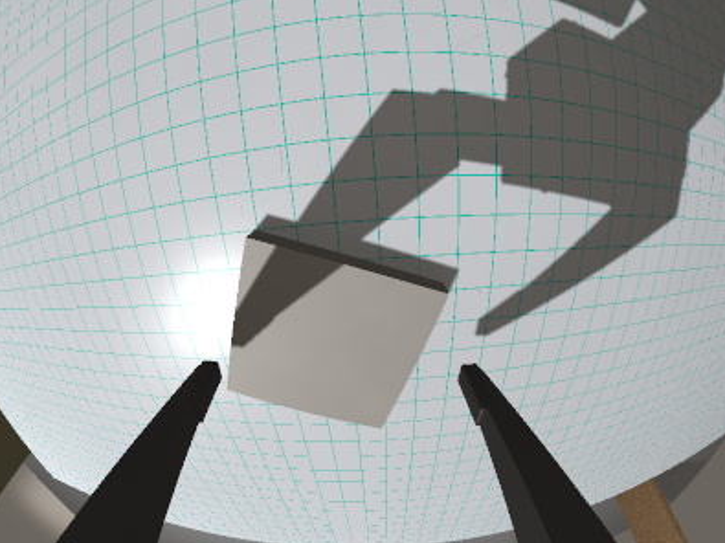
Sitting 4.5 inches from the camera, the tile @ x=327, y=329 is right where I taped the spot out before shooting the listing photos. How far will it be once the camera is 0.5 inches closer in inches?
4 inches

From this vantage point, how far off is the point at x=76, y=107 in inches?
3.4 inches

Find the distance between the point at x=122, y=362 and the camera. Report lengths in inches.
5.3 inches

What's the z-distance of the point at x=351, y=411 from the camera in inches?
5.1 inches

